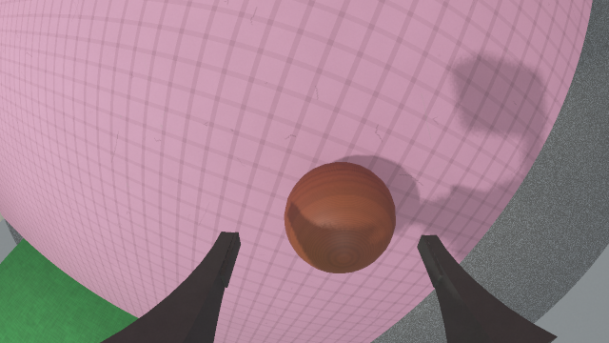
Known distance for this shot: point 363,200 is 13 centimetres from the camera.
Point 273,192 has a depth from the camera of 20 centimetres.
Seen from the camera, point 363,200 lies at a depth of 13 centimetres.
